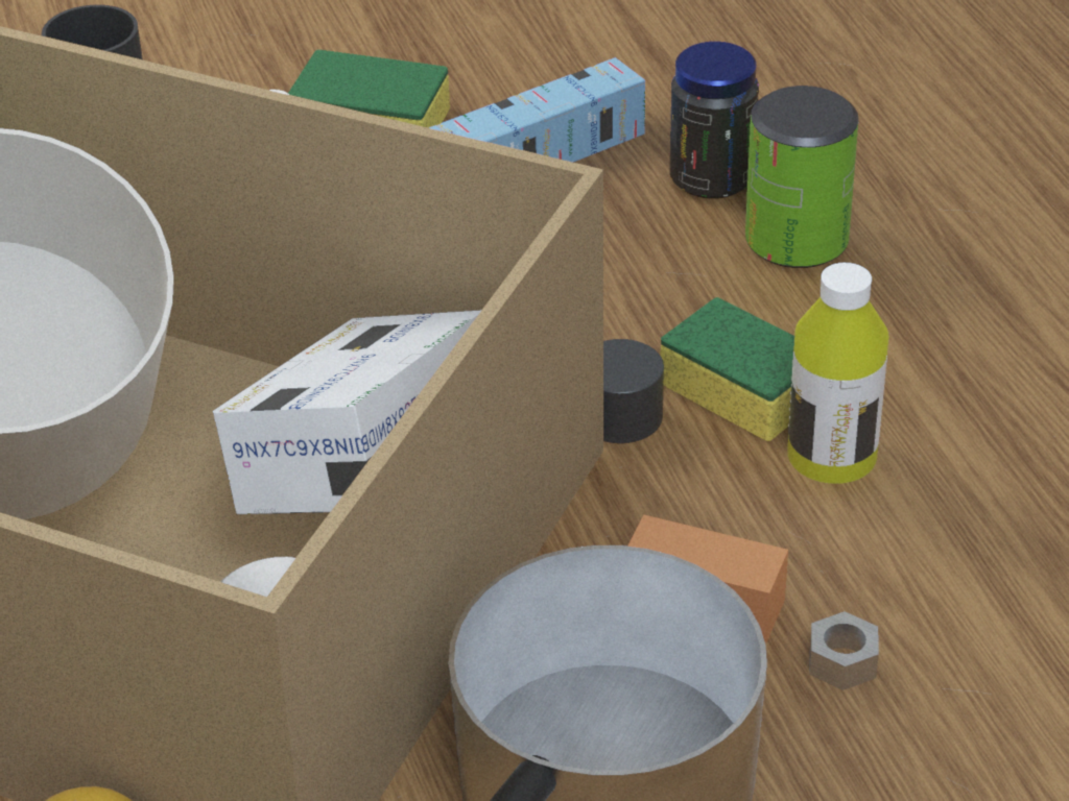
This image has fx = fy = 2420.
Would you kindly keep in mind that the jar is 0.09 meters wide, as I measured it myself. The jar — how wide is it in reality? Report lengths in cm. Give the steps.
Actual span = 9.0 cm (your figure)
Answer: 9.0 cm
